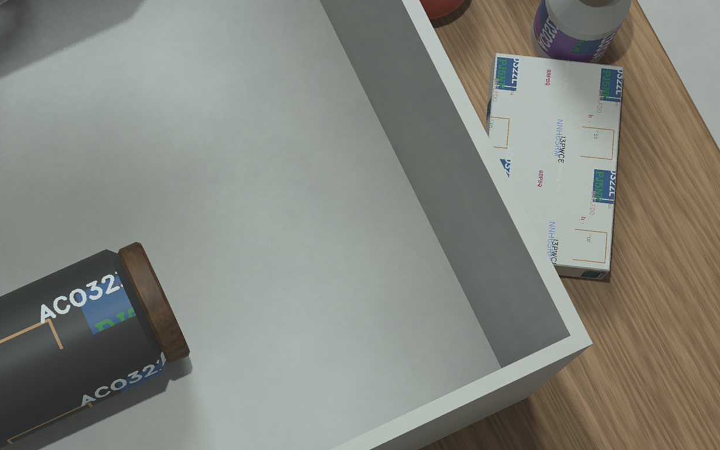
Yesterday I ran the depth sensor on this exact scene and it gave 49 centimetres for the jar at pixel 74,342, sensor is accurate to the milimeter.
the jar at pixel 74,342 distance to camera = 49 centimetres
